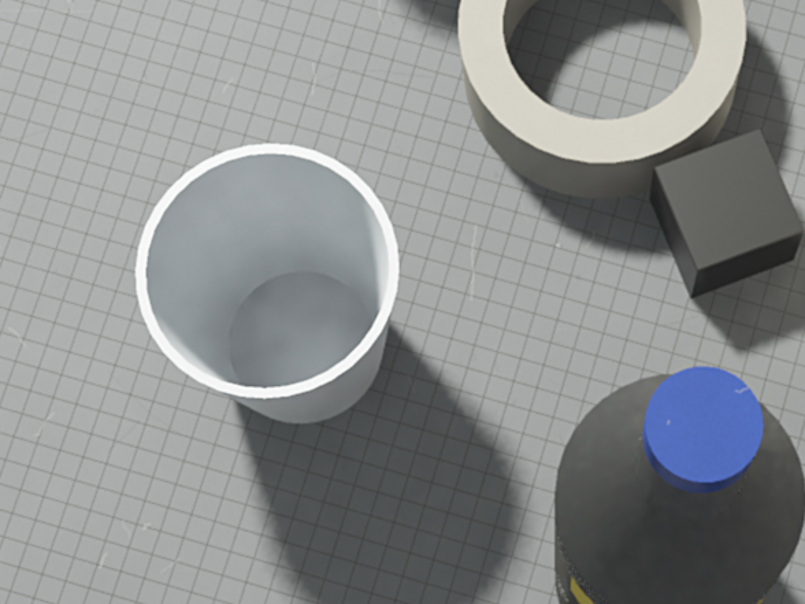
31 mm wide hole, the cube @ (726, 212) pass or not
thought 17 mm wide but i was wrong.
No.
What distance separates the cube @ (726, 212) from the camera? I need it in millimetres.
The cube @ (726, 212) sits 879 mm from the camera.
